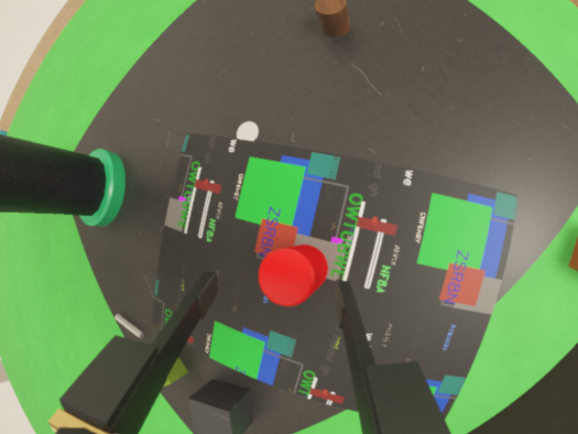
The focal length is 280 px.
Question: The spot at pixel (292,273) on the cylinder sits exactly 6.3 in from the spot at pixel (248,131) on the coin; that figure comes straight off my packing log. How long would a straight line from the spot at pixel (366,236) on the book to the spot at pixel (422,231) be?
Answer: ~1.6 in

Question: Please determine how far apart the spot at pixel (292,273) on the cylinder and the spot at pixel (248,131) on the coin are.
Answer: 6.3 in

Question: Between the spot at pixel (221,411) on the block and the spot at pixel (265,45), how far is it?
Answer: ~14.8 in

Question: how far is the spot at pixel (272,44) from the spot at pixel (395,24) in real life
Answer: ~5.3 in

